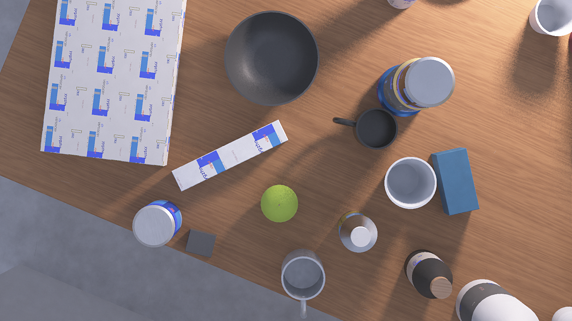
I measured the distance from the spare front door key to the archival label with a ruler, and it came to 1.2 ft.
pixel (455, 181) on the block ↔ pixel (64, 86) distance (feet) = 2.1
